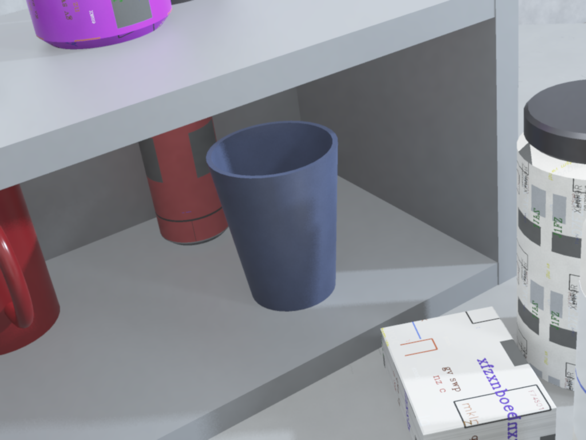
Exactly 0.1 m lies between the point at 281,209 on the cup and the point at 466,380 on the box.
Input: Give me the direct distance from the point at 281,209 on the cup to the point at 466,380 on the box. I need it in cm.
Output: 10 cm
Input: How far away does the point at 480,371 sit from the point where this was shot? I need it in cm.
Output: 31 cm
